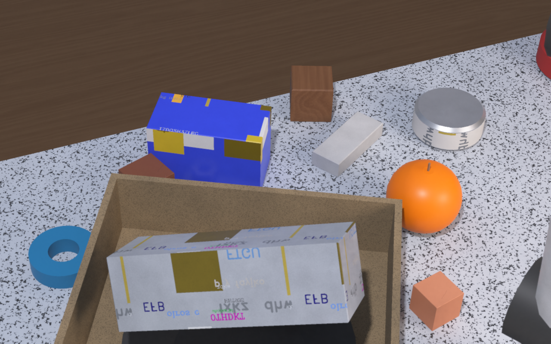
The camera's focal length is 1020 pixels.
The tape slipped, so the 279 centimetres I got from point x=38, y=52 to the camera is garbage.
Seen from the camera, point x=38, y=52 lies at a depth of 264 centimetres.
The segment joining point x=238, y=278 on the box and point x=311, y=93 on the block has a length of 40 centimetres.
